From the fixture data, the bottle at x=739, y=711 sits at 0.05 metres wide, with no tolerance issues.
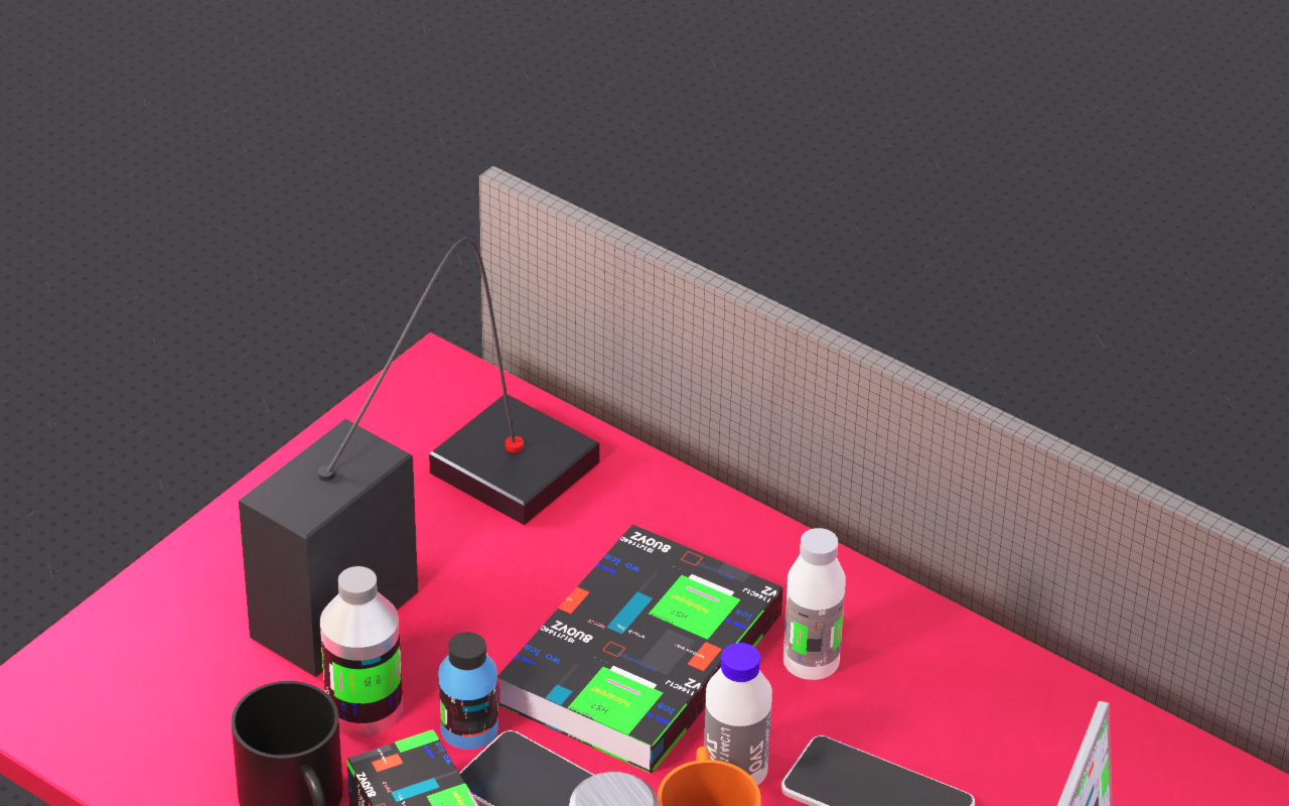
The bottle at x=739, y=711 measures 0.05 metres across.
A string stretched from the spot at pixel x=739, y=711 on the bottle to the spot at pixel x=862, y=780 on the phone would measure 0.13 metres.
